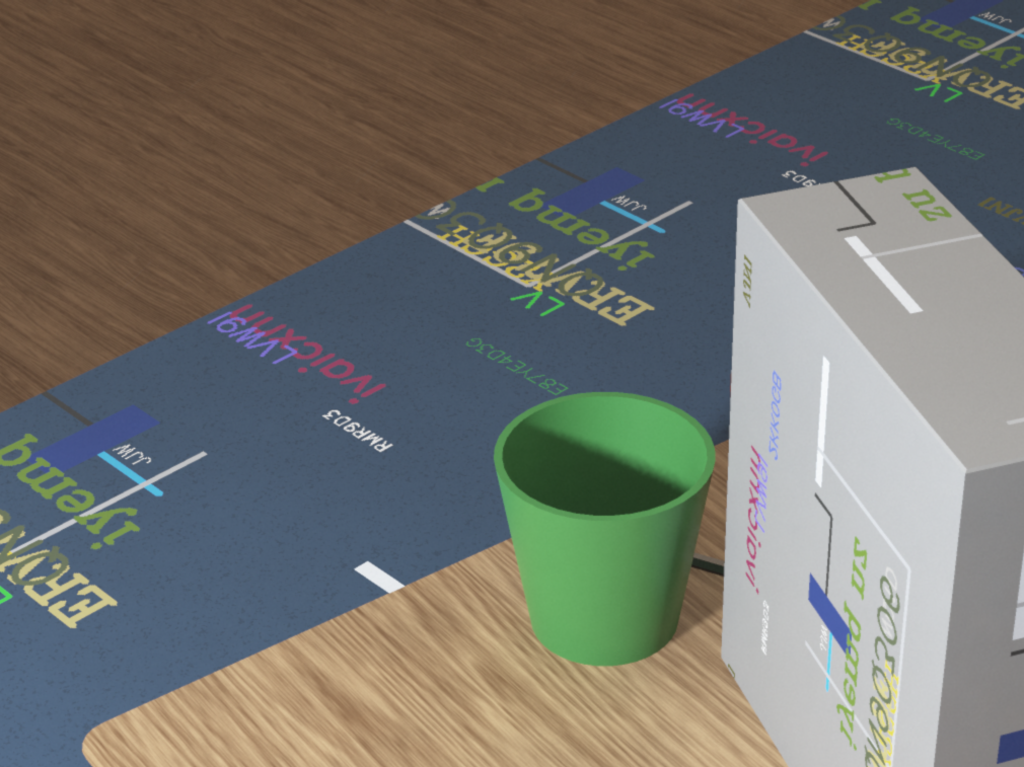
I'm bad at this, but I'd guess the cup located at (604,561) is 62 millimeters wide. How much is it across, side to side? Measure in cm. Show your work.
Distance from the camera: about 82.5 cm
Opposite edges: (514, 548), (704, 505)
Size in pixels = sqrt((704 - 514)^2 + (548 - 505)^2) = 195 px
Focal length: about 2320 px
Physical size = distance from the camera * size in pixels / focal length = 82.5 * 195 / 2320 = 6.9 cm
